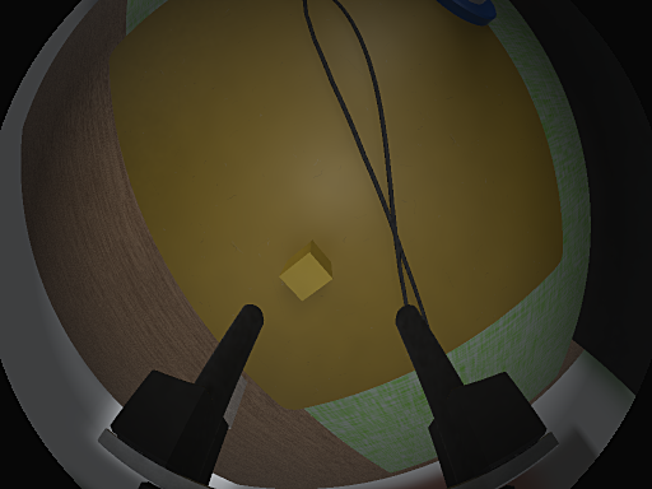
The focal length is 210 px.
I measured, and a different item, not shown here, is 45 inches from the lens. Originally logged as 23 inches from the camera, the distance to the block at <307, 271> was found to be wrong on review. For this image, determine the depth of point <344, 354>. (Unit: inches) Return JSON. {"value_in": 7.7}
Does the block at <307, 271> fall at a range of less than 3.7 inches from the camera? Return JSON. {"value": false}
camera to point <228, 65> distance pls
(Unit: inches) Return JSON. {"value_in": 5}
